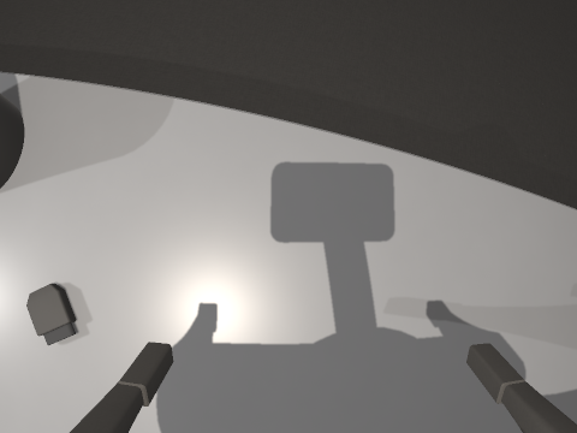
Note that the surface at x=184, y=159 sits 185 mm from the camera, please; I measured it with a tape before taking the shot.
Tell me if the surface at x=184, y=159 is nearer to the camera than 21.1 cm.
yes
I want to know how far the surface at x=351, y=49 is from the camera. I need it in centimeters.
107.1
